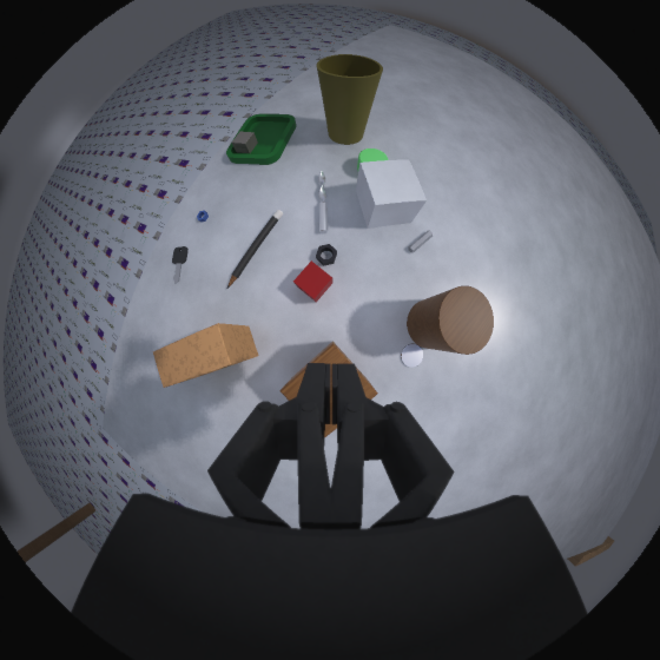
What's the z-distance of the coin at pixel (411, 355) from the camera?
23.7cm

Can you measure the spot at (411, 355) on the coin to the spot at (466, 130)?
37.2cm

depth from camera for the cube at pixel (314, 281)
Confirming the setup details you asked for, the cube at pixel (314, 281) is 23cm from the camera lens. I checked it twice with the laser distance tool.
23cm

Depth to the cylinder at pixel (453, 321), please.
17.1cm

